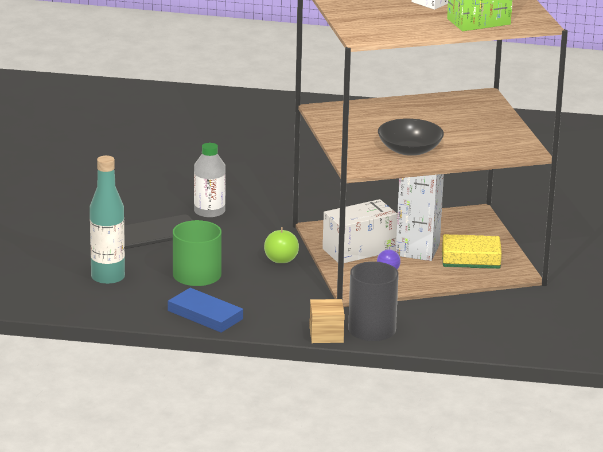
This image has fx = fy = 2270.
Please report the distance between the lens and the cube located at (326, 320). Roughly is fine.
385 cm

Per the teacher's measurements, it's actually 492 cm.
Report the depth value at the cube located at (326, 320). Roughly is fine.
492 cm

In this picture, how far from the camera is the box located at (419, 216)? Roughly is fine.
522 cm

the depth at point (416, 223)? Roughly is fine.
523 cm

